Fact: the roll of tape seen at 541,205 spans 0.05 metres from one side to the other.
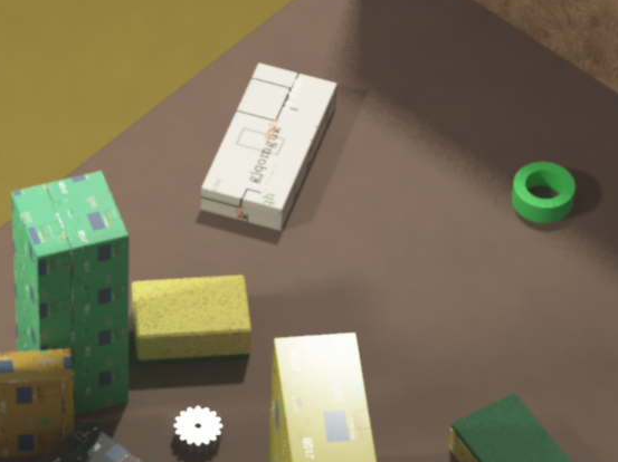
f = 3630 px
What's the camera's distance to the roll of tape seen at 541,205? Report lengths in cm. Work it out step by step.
Real size = 5.0 cm (your figure)
Edges: (513, 188), (572, 196)
Apparent size = √((572 - 513)² + (196 - 188)²) = 60 px
Distance = focal length × real size / apparent size = 3630 × 5.0 / 60 = 302.5 cm
